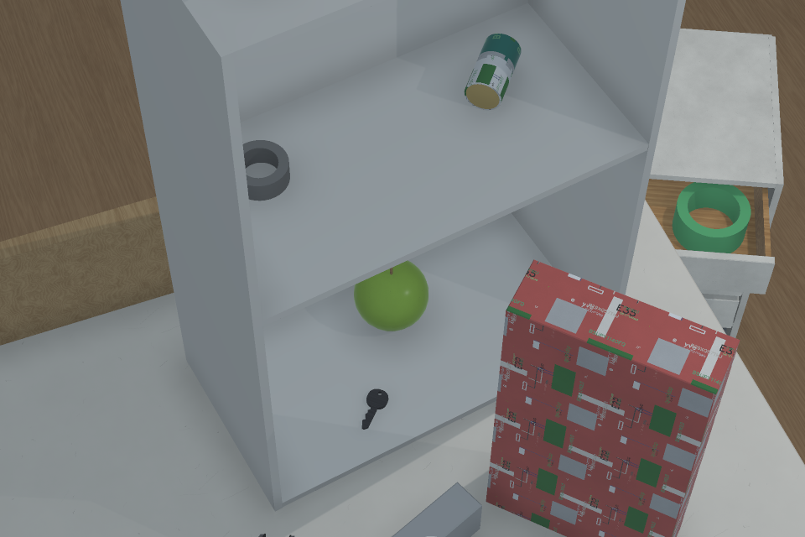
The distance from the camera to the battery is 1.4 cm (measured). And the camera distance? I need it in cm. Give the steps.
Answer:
1.4 cm can't be right, so I'll go by the picture.
Physical size ≈ 3.1 cm
Opposite edges: (475, 64), (509, 78)
Apparent size = sqrt((509 - 475)^2 + (78 - 64)^2) = 37 px
Focal length ≈ 1640 px
Distance = focal length * physical size / apparent size = 1640 * 3.1 / 37 = 137.4 cm
